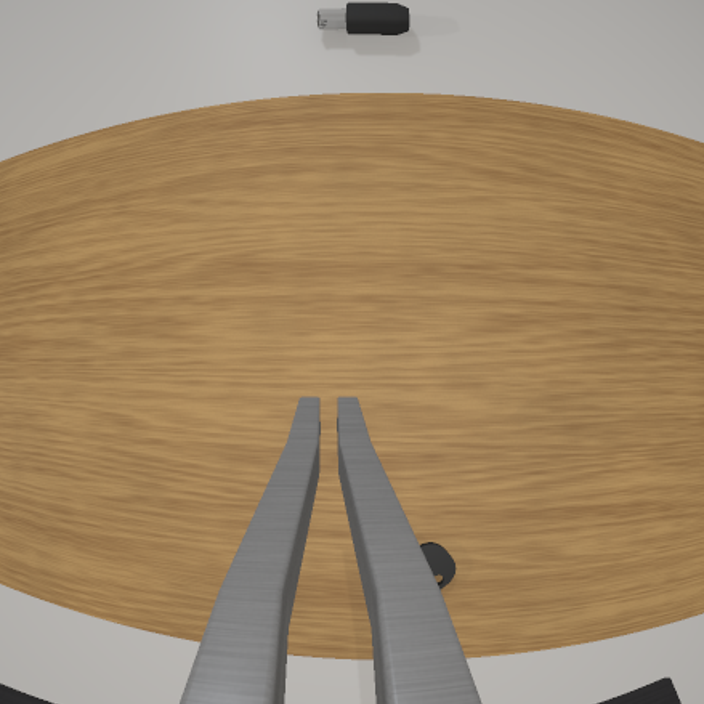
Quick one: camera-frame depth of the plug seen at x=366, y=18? About 17.4 centimetres.
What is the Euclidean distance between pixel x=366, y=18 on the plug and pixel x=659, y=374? About 21.4 centimetres.
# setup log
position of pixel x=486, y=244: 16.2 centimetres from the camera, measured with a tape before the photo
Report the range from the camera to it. 16.2 centimetres.
